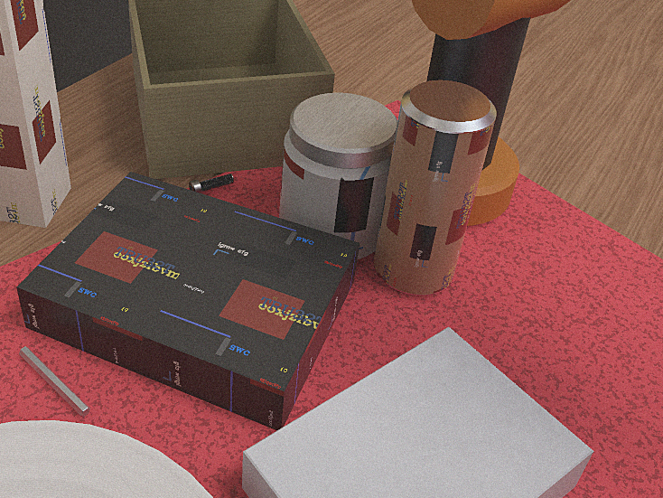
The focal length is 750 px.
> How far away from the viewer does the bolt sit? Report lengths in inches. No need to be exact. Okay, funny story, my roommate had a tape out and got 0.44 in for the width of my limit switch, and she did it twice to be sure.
22 in
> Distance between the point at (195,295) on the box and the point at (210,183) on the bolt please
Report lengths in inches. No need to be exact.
6 in
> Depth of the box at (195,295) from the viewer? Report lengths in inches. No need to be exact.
17 in
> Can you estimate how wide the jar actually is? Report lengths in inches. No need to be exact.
3 in
